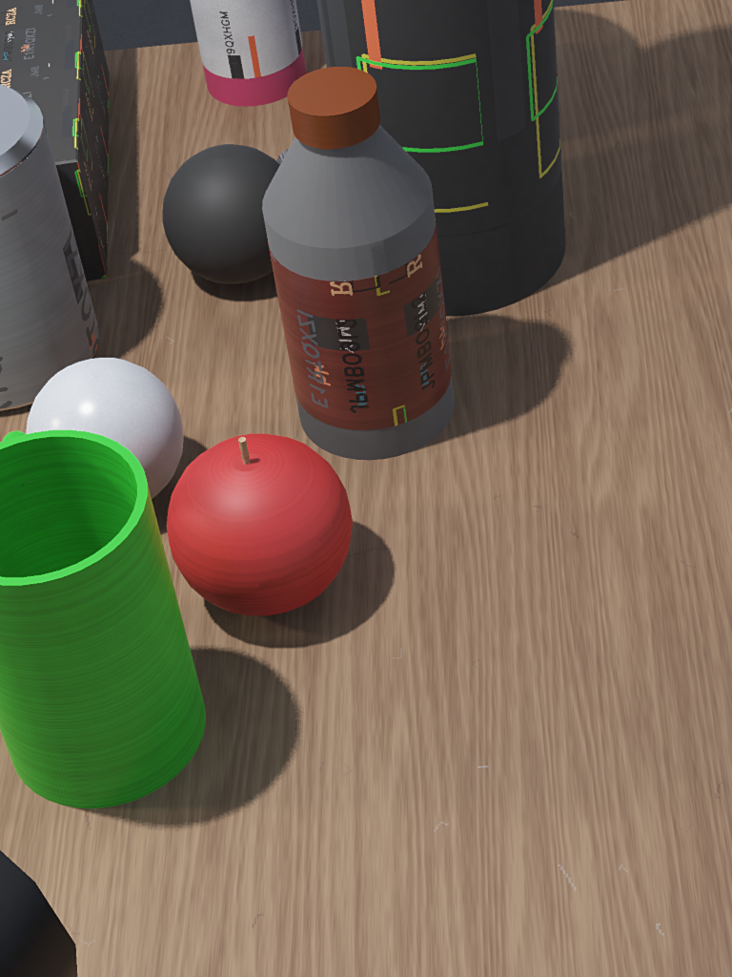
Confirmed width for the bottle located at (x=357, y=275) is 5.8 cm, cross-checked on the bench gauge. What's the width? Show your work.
Real size = 5.8 cm, as given
No estimate is needed, so the answer is 5.8 cm.
